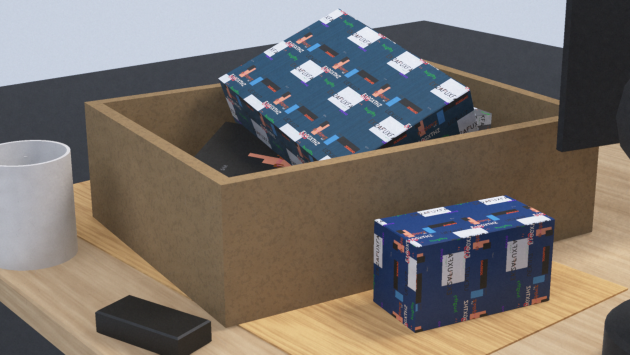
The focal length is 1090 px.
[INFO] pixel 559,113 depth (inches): 37
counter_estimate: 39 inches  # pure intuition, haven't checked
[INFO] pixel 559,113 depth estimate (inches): 37
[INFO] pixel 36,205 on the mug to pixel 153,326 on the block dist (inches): 8
